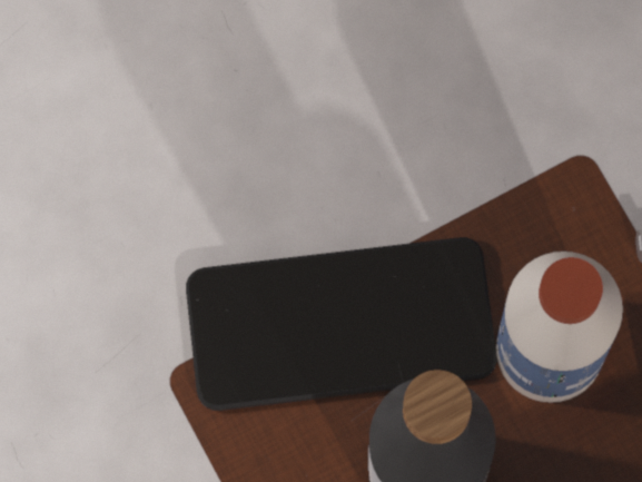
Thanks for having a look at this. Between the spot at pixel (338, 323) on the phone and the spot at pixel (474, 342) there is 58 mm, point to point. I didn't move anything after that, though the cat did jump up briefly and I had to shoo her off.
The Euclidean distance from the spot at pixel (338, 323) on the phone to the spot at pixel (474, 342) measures 58 mm.
